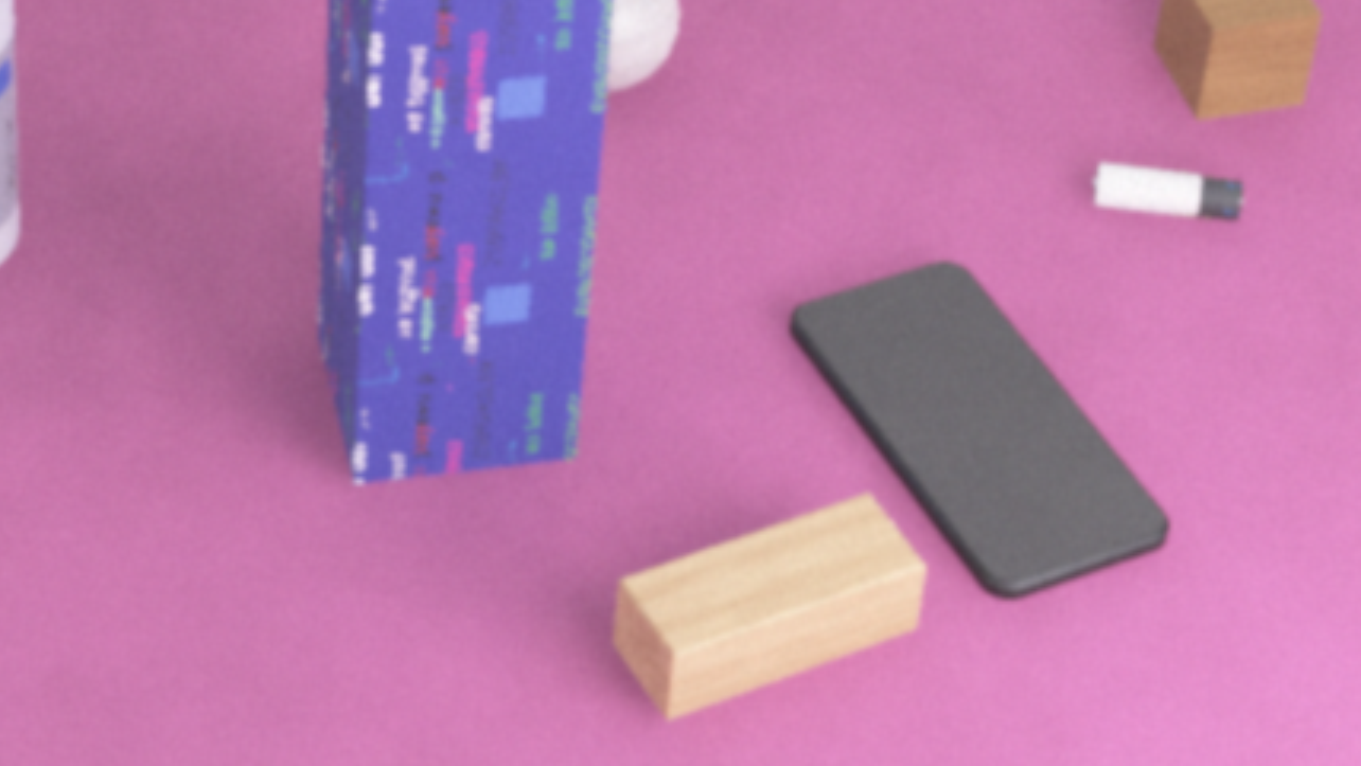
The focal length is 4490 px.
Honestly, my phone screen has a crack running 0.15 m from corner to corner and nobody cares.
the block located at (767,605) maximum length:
0.09 m
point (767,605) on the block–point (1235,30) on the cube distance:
0.32 m
